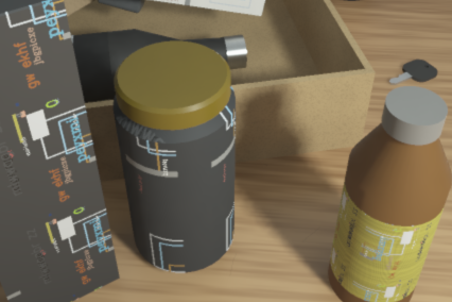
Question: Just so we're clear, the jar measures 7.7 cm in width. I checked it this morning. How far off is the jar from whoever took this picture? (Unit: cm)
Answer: 37.8 cm

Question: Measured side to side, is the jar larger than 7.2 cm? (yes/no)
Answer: Yes

